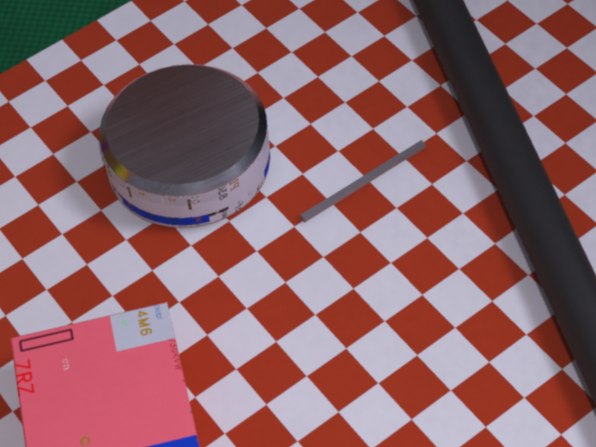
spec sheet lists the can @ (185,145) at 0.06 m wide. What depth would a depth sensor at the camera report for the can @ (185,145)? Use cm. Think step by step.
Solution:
True size ≈ 6.0 cm (given)
Endpoints: (105, 165), (267, 125)
Size in the image = √((267 − 105)² + (165 − 125)²) = 167 px
Focal length ≈ 1250 px
Depth = focal length × true size / size in the image = 1250 × 6.0 / 167 = 44.9 cm
